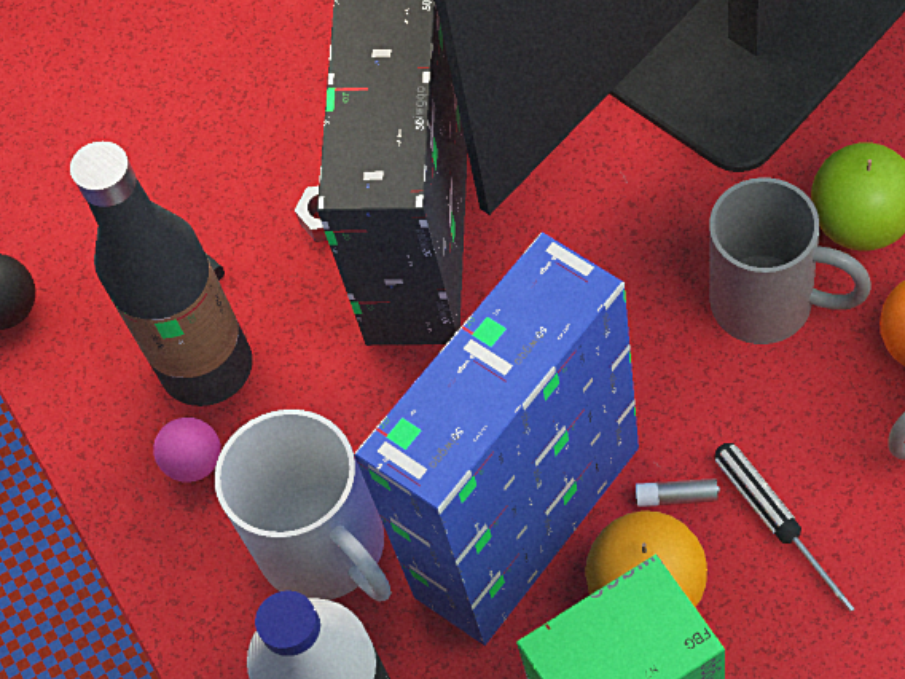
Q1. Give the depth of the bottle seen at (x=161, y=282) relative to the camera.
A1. 107.2 cm

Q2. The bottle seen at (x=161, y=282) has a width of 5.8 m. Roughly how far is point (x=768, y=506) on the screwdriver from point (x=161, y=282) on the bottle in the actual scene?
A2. 37.8 cm

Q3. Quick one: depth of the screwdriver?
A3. 115.8 cm

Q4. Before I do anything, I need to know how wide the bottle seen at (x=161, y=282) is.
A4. It looks closer to 5.8 cm, so I'd double-check that 5.8 m.

